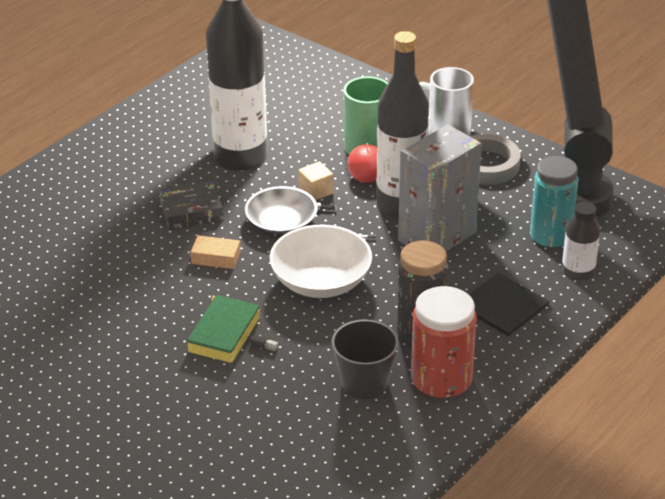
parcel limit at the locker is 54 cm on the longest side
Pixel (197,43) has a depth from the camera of 434 cm.
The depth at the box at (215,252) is 235 cm.
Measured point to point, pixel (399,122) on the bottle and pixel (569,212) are 28 cm apart.
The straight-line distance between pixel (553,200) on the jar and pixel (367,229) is 29 cm.
